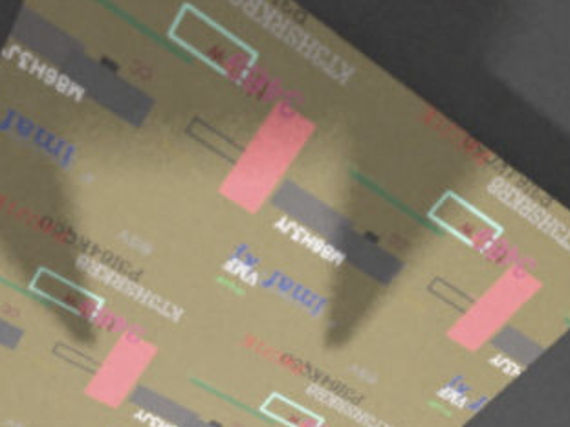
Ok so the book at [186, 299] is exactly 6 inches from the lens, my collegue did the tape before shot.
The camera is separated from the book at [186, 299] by 6 inches.
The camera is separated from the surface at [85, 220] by 6 inches.
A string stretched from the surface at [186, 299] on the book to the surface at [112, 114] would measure 2 inches.
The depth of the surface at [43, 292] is 6 inches.
